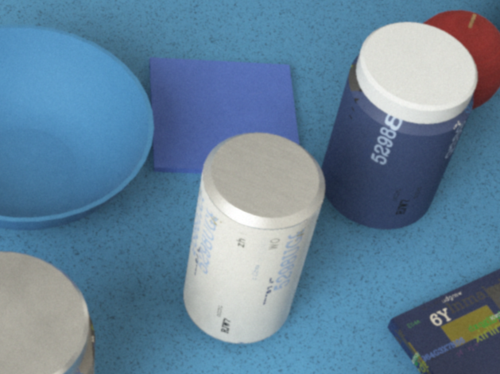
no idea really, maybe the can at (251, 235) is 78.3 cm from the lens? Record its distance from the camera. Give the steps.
True span ≈ 6.4 cm
Opposite edges: (193, 228), (308, 248)
Span in pixels = sqrt((308 - 193)^2 + (248 - 228)^2) = 117 px
Focal length ≈ 1170 px
Distance from the camera = focal length * true span / span in pixels = 1170 * 6.4 / 117 = 64.0 cm
